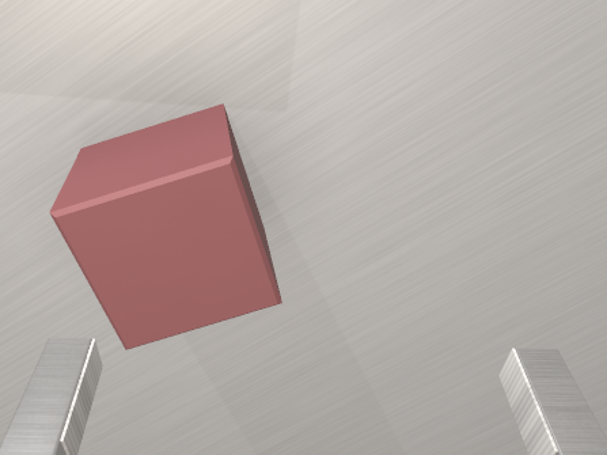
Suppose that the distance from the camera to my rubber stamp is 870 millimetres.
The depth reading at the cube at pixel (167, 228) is 158 millimetres.
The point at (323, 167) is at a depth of 219 millimetres.
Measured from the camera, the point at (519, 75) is 215 millimetres away.
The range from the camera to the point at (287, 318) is 252 millimetres.
